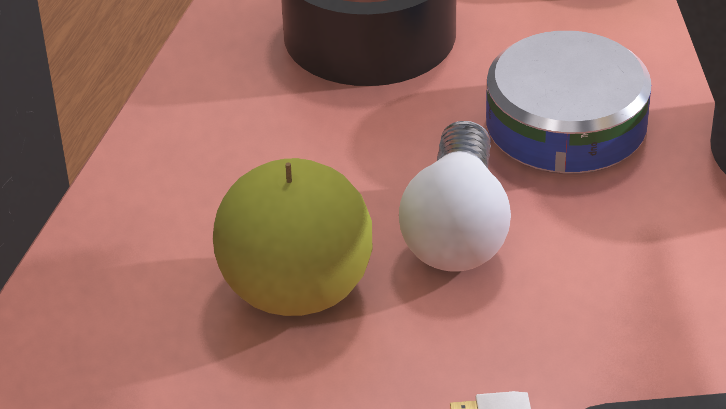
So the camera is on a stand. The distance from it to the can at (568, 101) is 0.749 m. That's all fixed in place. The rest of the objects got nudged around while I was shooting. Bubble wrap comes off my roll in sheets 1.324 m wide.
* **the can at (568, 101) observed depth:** 0.749 m.
